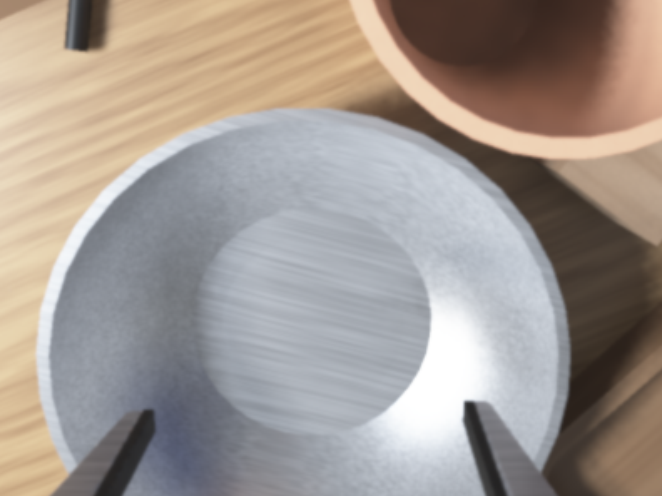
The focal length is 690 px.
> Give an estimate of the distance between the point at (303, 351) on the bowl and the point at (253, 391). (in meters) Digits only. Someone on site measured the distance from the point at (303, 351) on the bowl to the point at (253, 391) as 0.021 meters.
0.021
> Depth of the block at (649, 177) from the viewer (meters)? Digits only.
0.176
